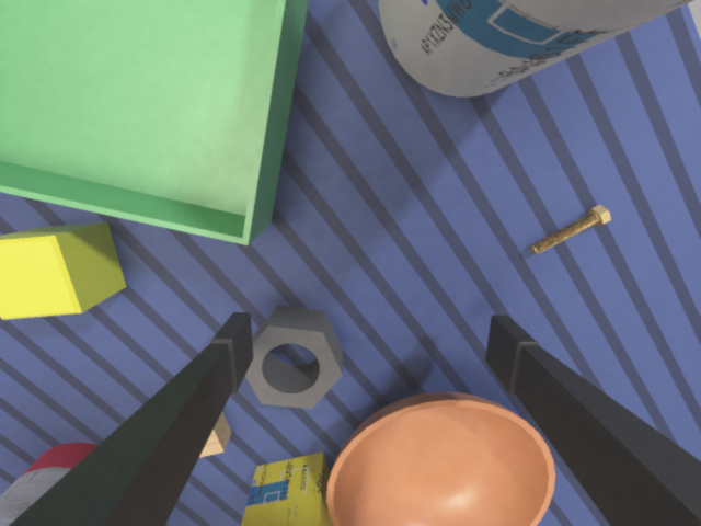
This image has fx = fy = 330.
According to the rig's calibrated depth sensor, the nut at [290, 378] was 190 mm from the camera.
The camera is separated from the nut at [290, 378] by 190 mm.
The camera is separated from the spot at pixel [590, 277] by 191 mm.
